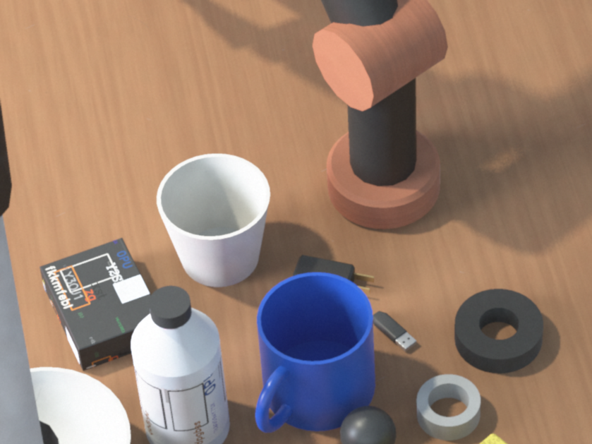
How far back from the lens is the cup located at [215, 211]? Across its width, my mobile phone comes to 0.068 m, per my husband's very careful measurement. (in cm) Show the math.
Real span: about 8.7 cm
Endpoints: (158, 209), (263, 228)
Span in the image = sqrt((263 - 158)^2 + (228 - 209)^2) = 107 px
Focal length: about 2280 px
Distance from the camera = focal length * real span / span in the image = 2280 * 8.7 / 107 = 185.4 cm
